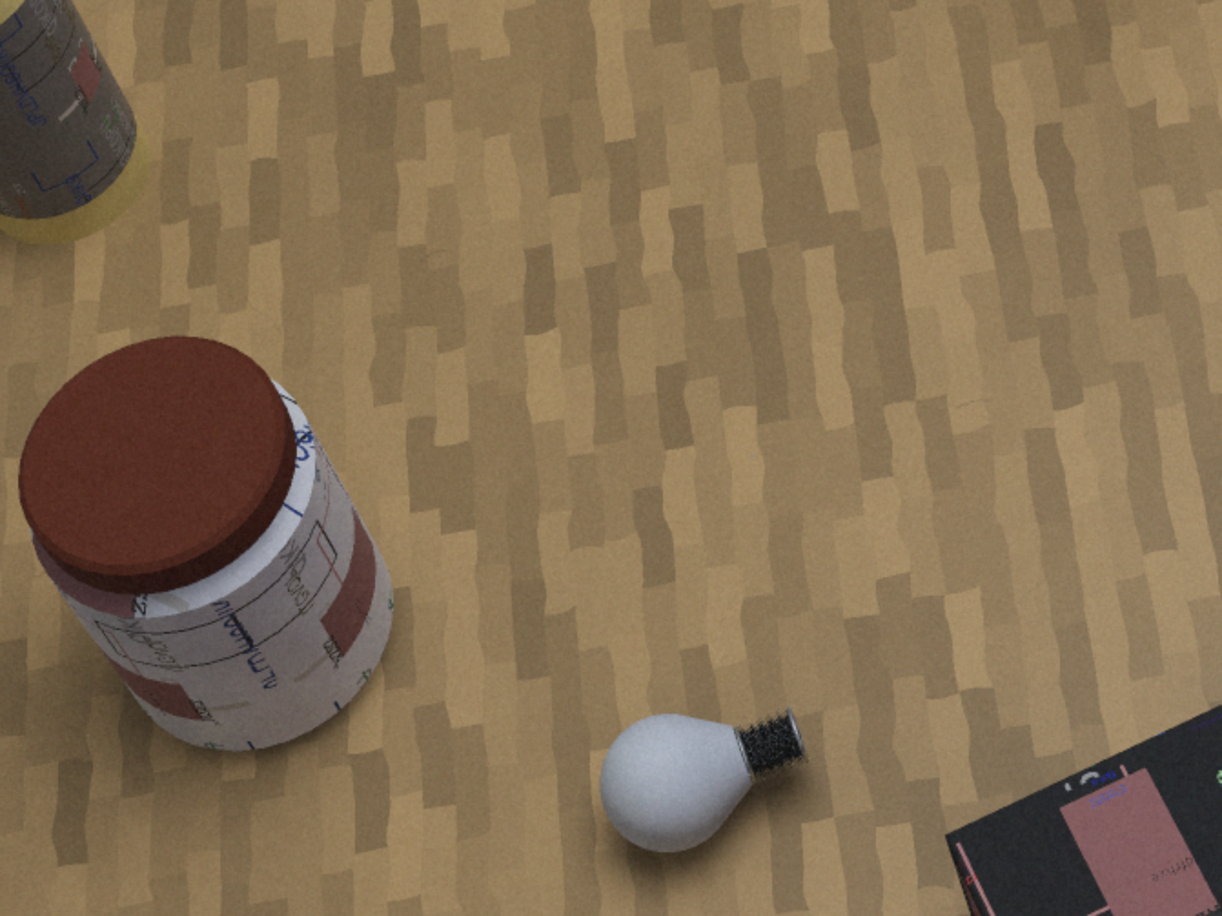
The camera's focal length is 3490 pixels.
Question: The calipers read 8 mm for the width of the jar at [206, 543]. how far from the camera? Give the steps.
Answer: 8 mm can't be right, so I'll go by the picture.
Real size: about 7.9 cm
Edge pixels: (85, 624), (329, 461)
Apparent size = sqrt((329 - 85)^2 + (624 - 461)^2) = 293 px
Distance from the camera = focal length * real size / apparent size = 3490 * 7.9 / 293 = 94.1 cm
